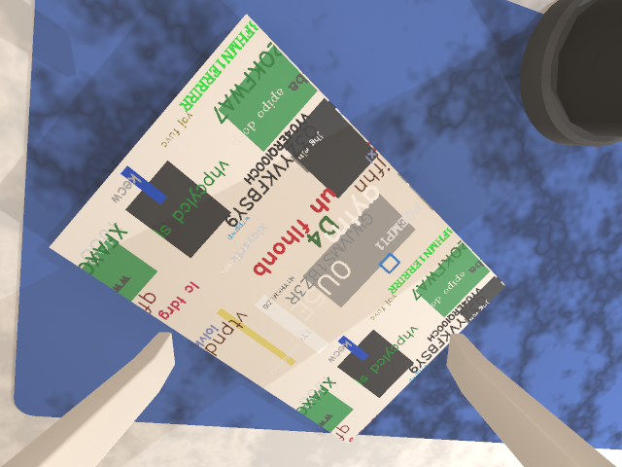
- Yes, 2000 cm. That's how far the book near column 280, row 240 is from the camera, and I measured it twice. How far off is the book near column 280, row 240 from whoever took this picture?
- 2000 cm can't be right. It looks like about 20.5 cm.
